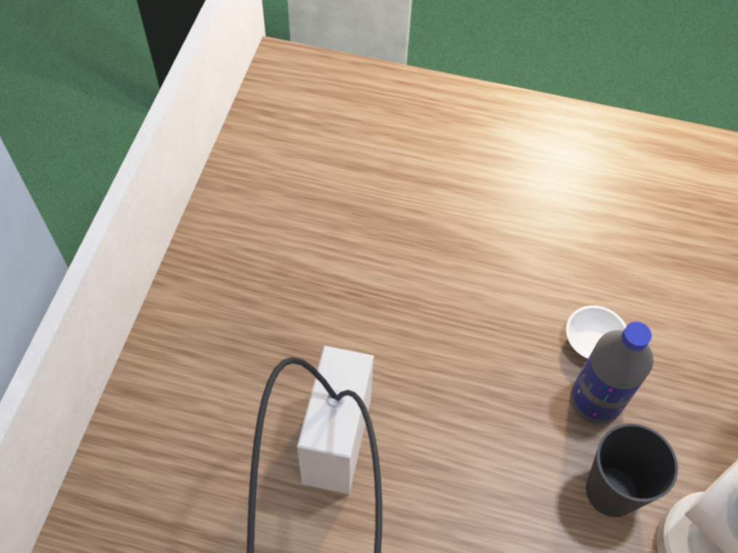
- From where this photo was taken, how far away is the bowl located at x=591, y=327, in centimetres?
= 118.2
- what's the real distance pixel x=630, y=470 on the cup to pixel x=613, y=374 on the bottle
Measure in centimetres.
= 14.5
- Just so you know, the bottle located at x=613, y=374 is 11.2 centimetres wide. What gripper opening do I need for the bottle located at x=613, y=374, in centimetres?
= 11.2
